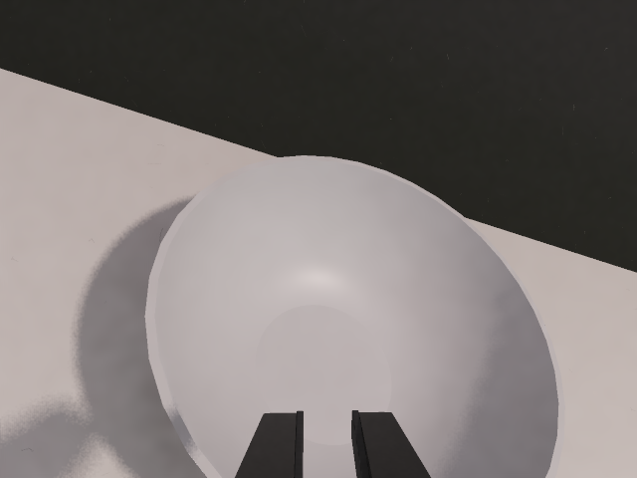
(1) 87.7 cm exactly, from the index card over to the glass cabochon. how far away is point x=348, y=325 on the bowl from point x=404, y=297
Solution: Roughly 3.4 cm.
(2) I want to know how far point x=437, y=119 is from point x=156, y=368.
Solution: Roughly 36.7 cm.
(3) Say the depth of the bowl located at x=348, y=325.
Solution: Roughly 25 cm.
